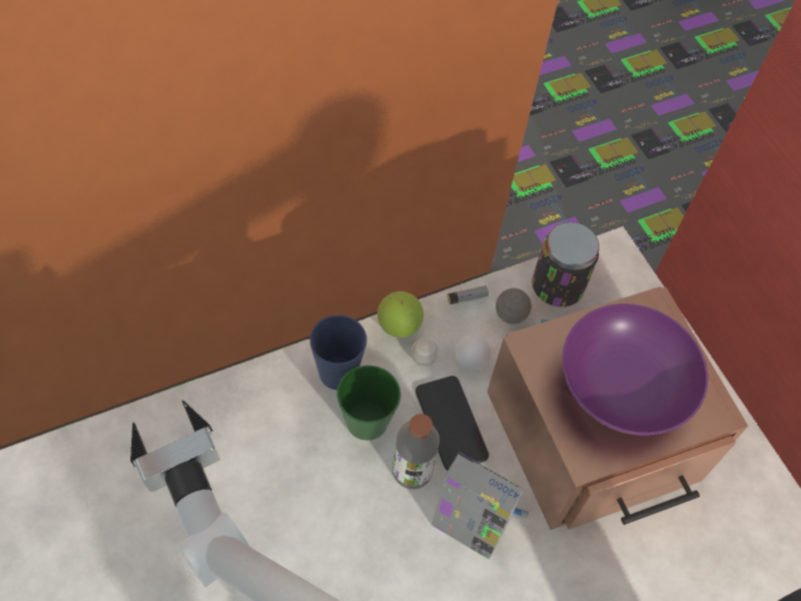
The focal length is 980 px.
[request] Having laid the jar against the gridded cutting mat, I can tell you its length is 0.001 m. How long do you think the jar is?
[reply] That 0.001 m doesn't fit this picture. I'd estimate 0.14 m.
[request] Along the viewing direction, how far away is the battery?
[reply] 1.57 m
